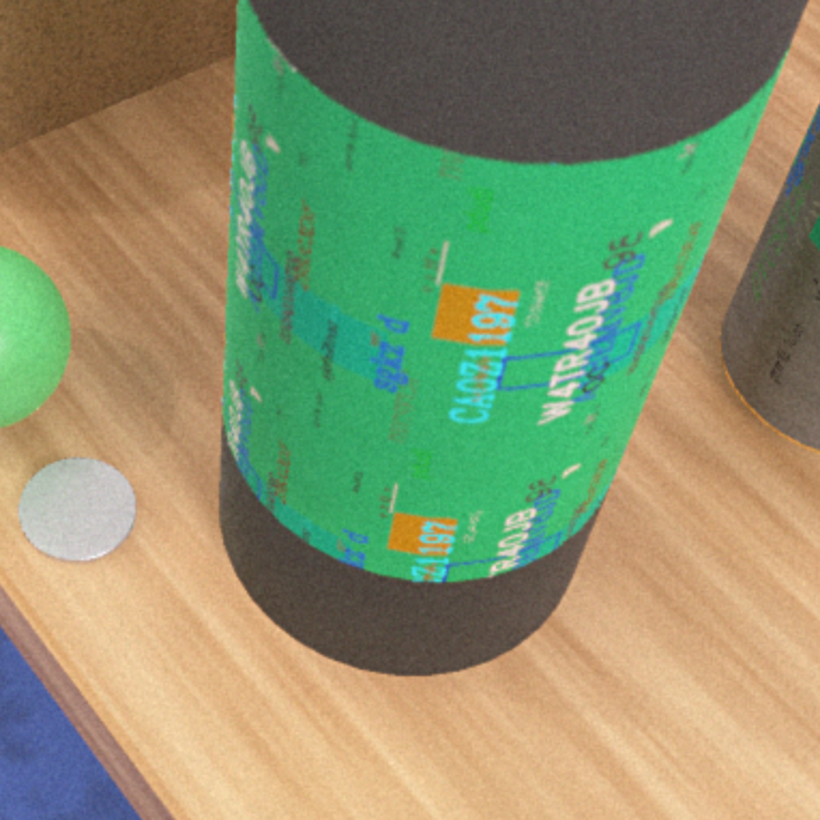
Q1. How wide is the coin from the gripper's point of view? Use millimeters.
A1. 25

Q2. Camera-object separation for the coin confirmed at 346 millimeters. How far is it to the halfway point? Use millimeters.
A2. 173

